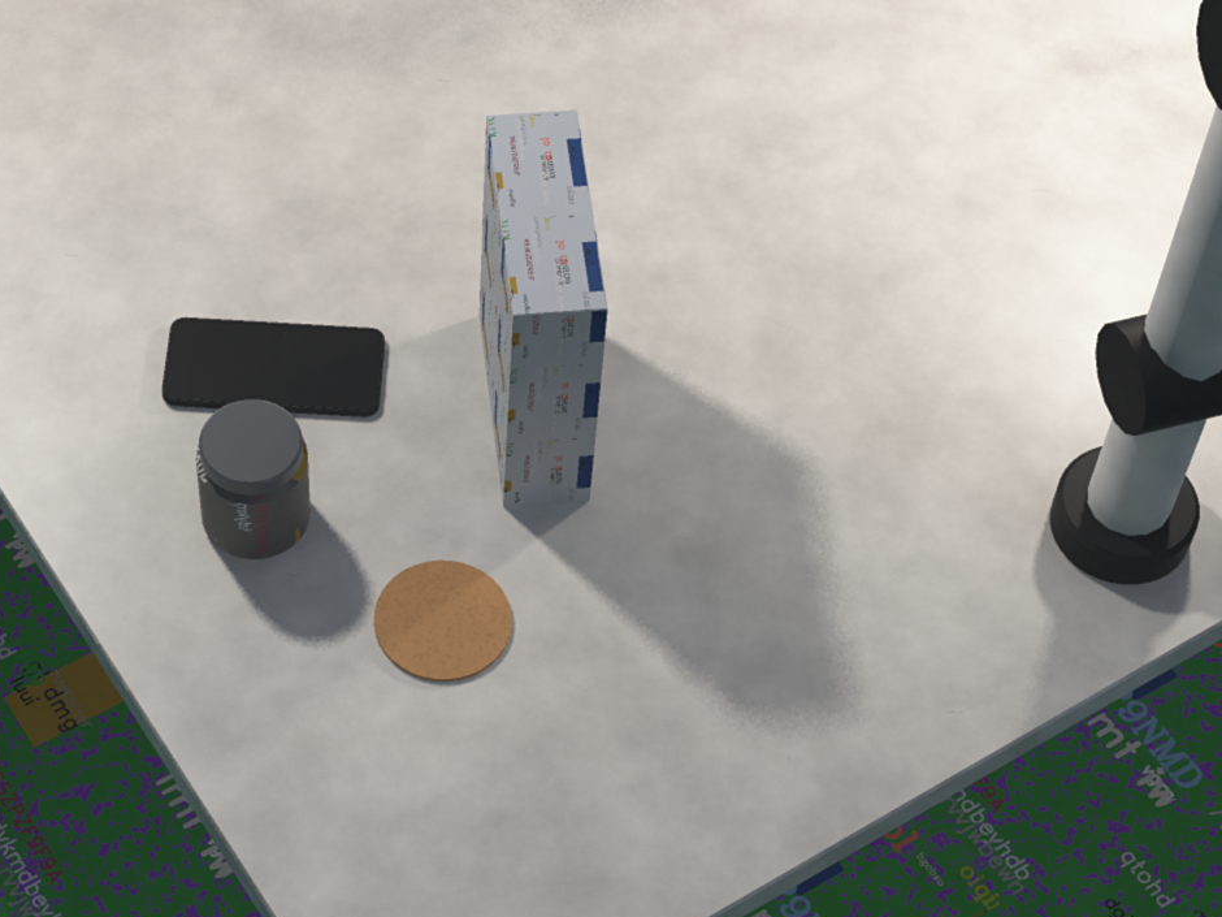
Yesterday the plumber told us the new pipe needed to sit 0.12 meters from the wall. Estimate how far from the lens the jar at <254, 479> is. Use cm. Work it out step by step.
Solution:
Actual size ~ 7.4 cm
Endpoints: (198, 481), (309, 476)
Size in pixels = sqrt((309 - 198)**2 + (481 - 476)**2) = 111 px
Focal length ~ 3060 px
Distance = focal length * actual size / size in pixels = 3060 * 7.4 / 111 = 204.0 cm
